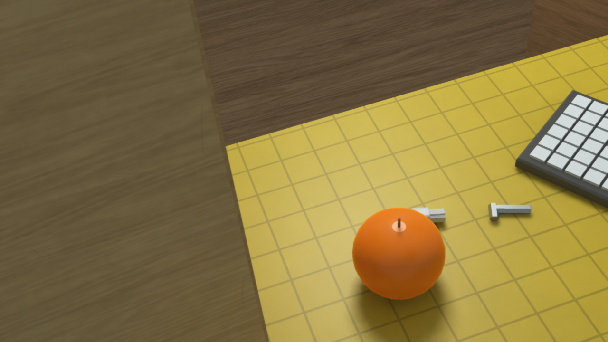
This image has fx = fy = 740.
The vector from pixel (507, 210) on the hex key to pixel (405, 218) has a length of 13.8 centimetres.
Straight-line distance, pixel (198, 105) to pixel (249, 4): 219.6 centimetres.
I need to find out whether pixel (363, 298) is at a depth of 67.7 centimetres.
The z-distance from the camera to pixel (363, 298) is 67.2 centimetres.
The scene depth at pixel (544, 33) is 184.1 centimetres.
